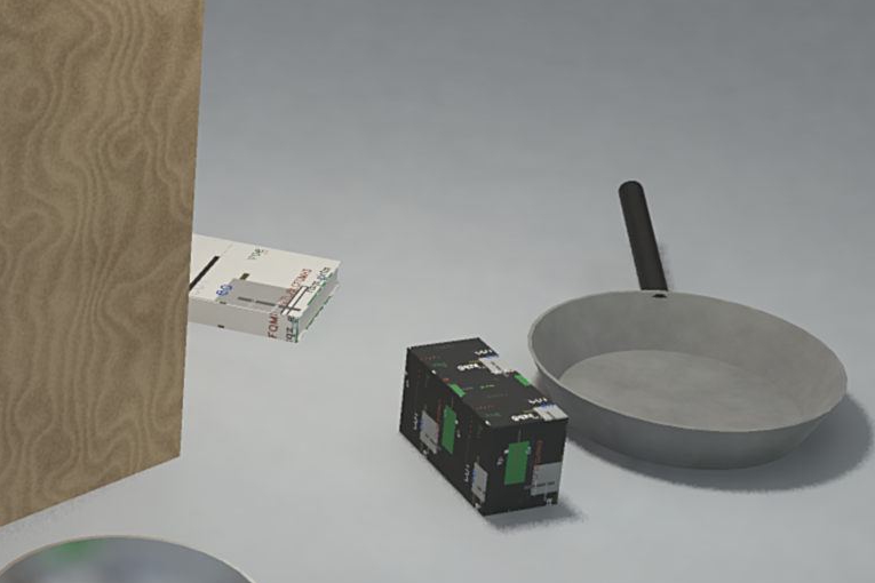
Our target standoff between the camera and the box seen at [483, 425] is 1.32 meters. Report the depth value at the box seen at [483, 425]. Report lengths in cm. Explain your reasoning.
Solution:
True size: about 15.5 cm
Opposite edges: (407, 348), (557, 498)
Size in pixels = sqrt((557 - 407)^2 + (498 - 348)^2) = 212 px
Focal length: about 2280 px
Distance = focal length * true size / size in pixels = 2280 * 15.5 / 212 = 166.7 cm
